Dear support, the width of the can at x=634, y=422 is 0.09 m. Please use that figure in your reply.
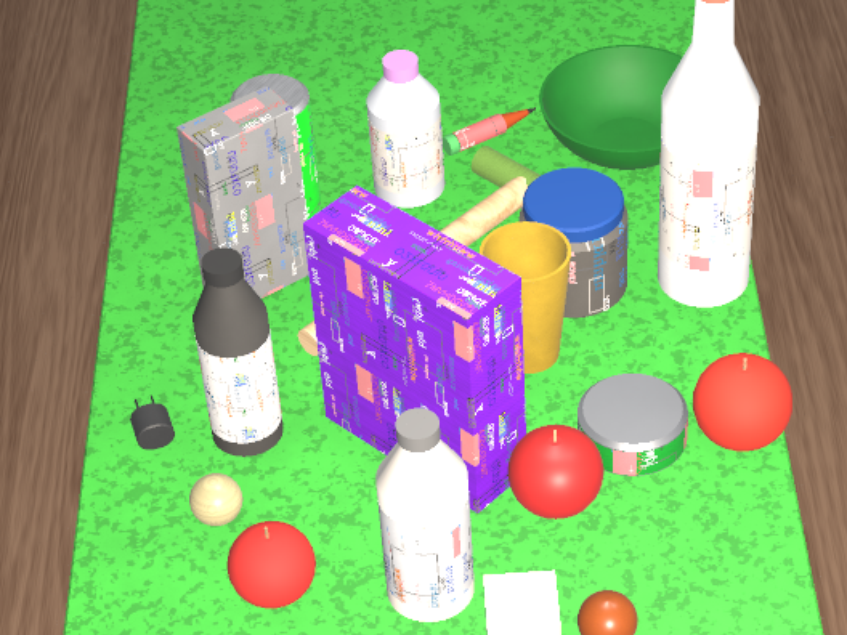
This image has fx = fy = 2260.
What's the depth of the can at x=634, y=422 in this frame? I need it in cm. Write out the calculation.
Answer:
Real size: about 9.0 cm (from the question)
Endpoints: (578, 424), (687, 424)
Apparent size = 687 - 578 = 109 px
Distance from the camera = focal length * real size / apparent size = 2260 * 9.0 / 109 = 186.6 cm
